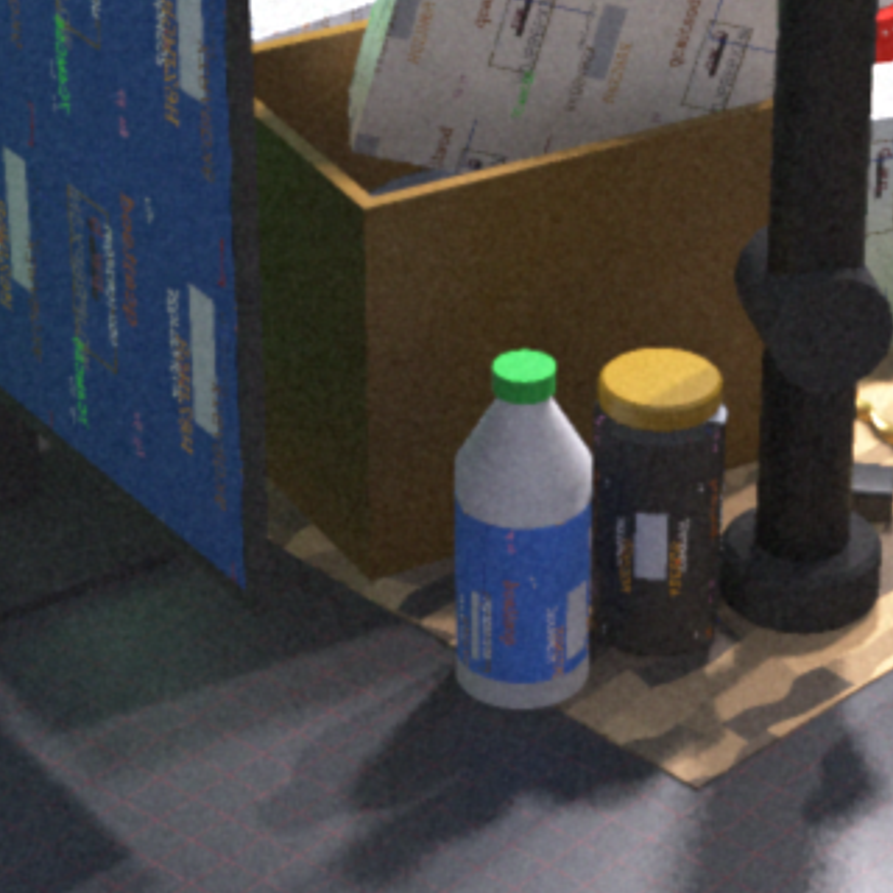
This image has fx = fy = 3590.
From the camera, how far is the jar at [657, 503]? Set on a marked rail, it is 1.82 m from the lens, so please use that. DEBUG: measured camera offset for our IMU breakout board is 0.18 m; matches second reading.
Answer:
1.82 m
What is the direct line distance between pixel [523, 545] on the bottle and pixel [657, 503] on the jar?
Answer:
0.08 m
